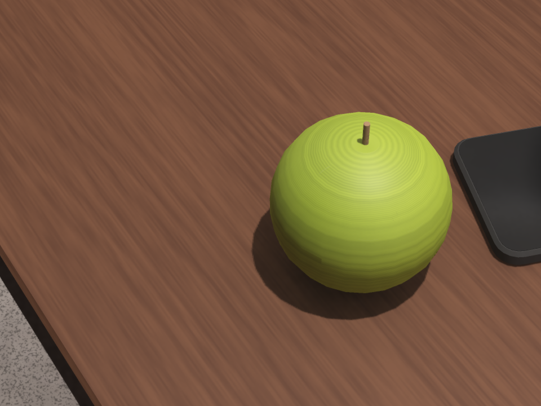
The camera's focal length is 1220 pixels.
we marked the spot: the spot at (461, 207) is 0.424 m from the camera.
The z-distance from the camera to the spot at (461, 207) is 0.424 m.
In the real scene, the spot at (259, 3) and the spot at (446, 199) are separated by 0.158 m, point to point.
